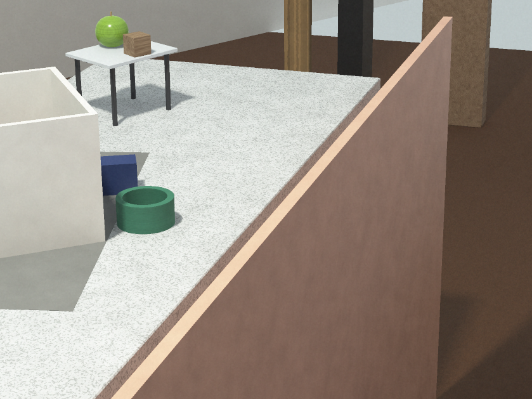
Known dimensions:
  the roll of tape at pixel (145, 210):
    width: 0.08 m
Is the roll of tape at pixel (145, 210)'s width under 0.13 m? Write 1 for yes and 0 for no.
1
